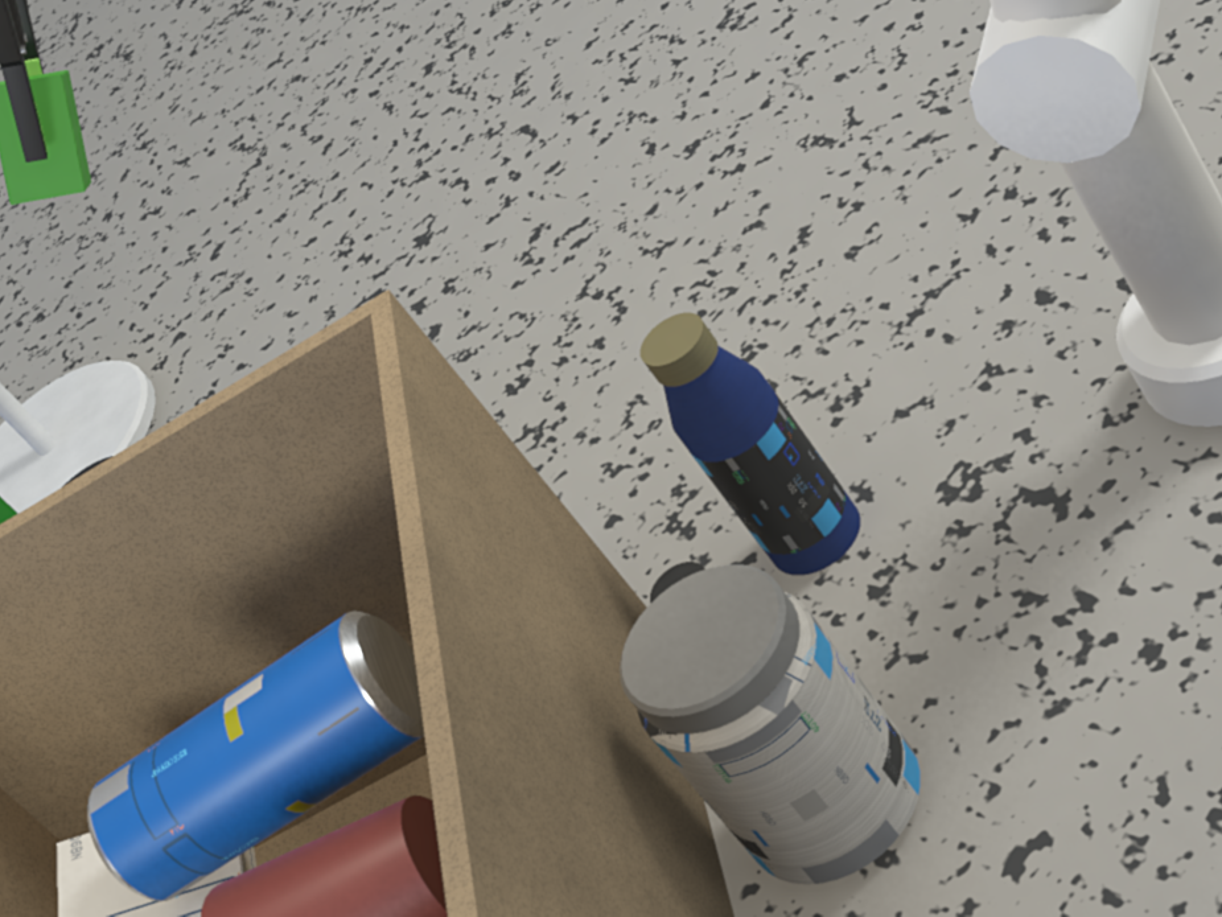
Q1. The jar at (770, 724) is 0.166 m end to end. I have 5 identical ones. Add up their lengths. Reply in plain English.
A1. It works out to 0.83 m.

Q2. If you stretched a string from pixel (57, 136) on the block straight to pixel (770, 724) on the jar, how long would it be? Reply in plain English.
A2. 0.578 m

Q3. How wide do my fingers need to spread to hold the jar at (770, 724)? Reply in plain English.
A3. 0.095 m

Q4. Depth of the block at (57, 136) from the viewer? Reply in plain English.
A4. That's 1.378 m.

